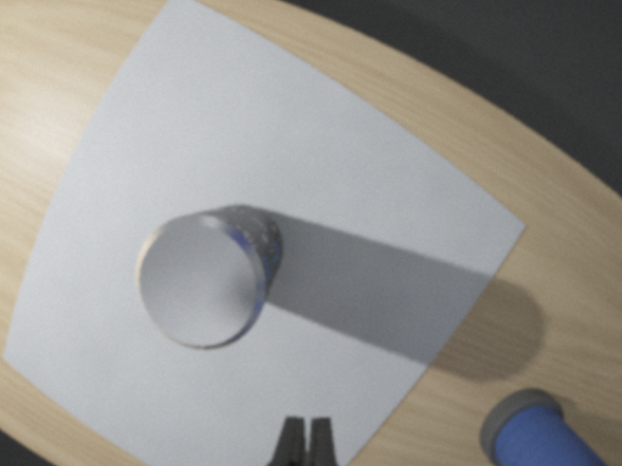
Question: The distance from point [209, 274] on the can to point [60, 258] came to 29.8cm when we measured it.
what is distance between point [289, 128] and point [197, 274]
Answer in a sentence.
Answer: As the crow flies, point [289, 128] to point [197, 274] is 21cm.

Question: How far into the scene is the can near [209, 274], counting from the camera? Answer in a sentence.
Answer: The depth of the can near [209, 274] is 23.9cm.

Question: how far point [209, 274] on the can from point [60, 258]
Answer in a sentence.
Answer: The distance from point [209, 274] on the can to point [60, 258] is 29.8cm.

